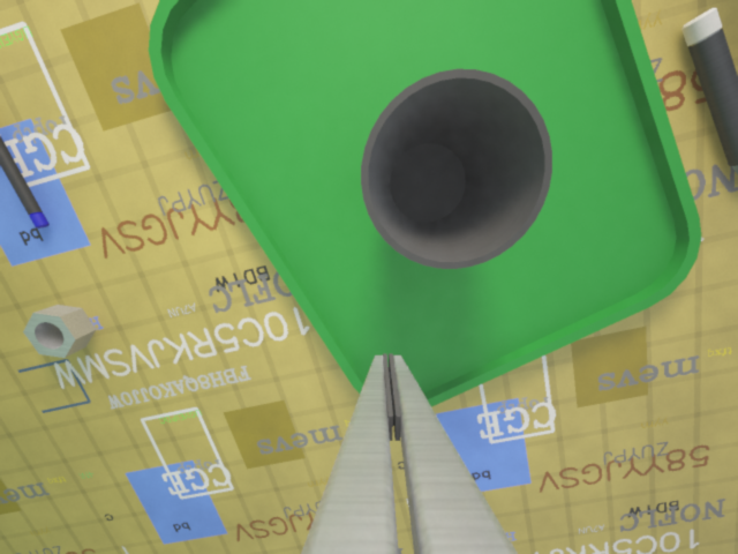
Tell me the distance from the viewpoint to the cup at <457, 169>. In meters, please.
0.19 meters.
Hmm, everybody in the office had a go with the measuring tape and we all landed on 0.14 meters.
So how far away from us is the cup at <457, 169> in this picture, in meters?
From what you told me, 0.14 meters.
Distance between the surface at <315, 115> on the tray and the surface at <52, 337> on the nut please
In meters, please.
Straight line: 0.18 meters.
